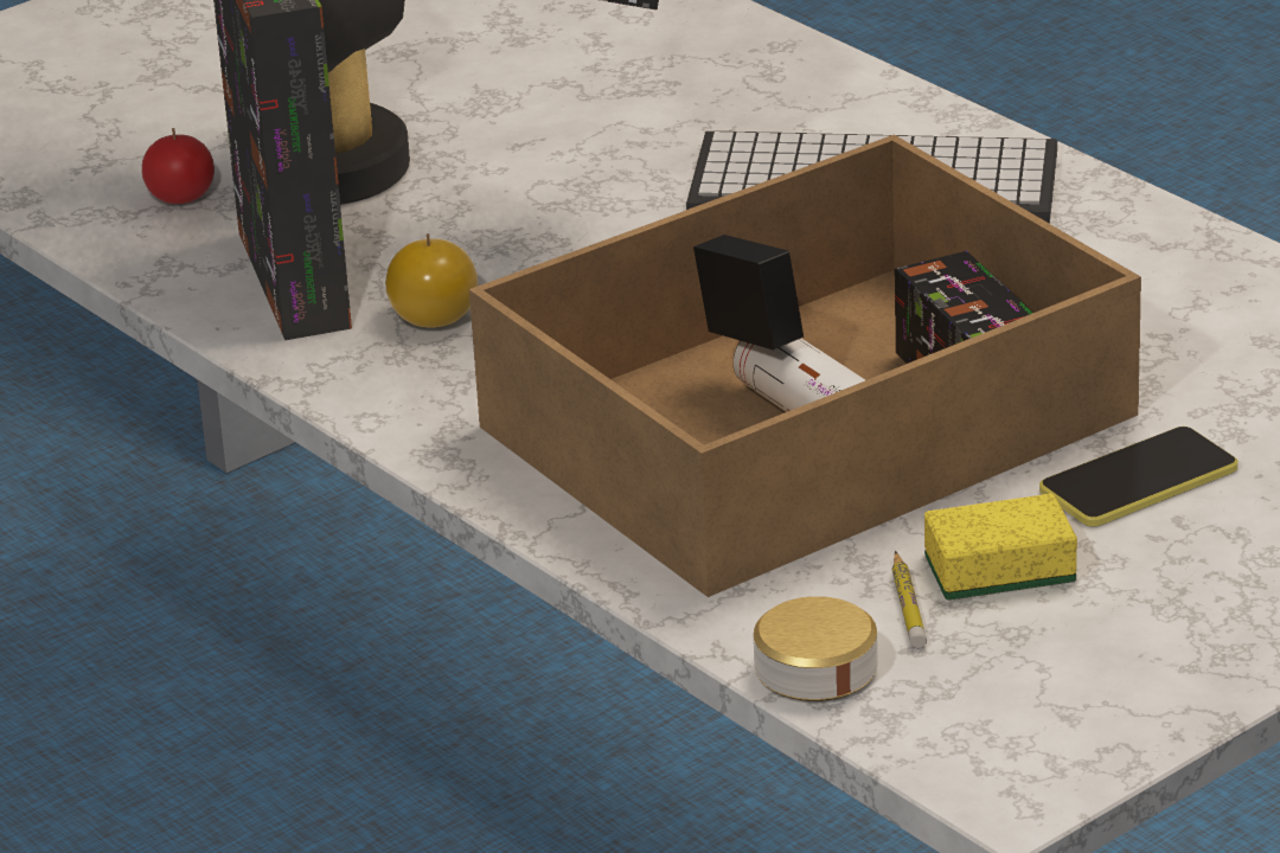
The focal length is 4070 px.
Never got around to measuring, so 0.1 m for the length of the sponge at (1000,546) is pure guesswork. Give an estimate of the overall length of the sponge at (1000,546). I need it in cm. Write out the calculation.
Distance from the camera ≈ 287.7 cm
Endpoints: (926, 557), (1075, 536)
Apparent size = √((1075 - 926)² + (557 - 536)²) = 150 px
True size = distance from the camera × apparent size / focal length = 287.7 × 150 / 4070 = 10.6 cm
